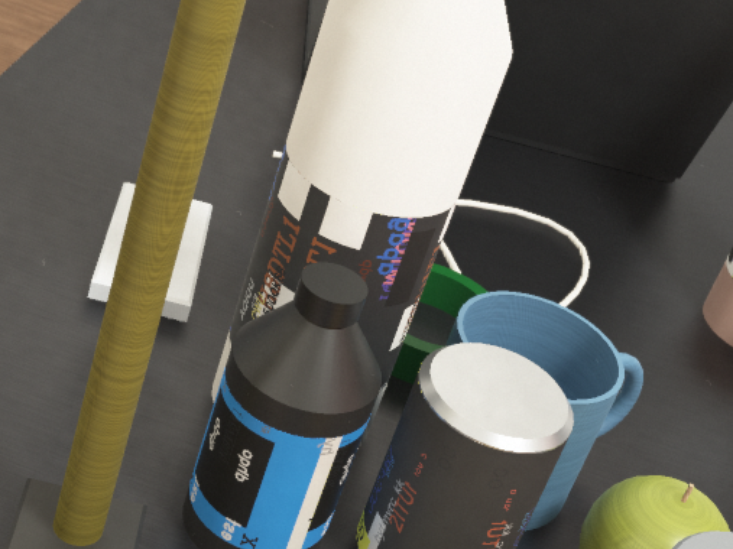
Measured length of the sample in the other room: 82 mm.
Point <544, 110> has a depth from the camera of 1094 mm.
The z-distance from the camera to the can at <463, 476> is 639 mm.
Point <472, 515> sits 650 mm from the camera.
